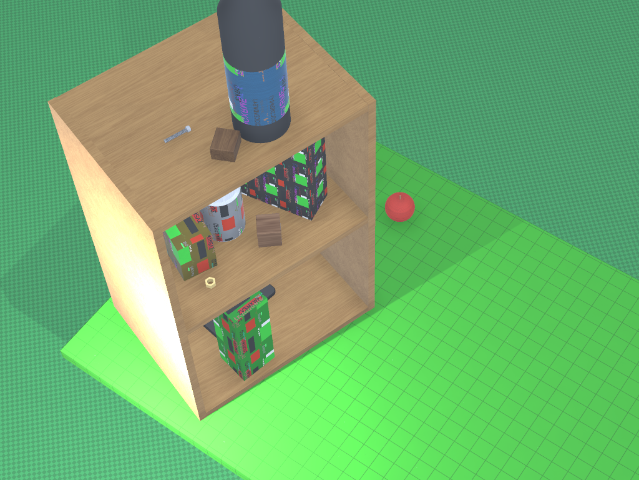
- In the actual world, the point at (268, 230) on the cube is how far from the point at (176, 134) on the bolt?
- 0.29 m
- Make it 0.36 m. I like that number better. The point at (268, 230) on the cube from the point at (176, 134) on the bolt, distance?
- 0.29 m
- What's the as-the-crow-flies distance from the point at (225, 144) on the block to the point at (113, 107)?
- 0.21 m
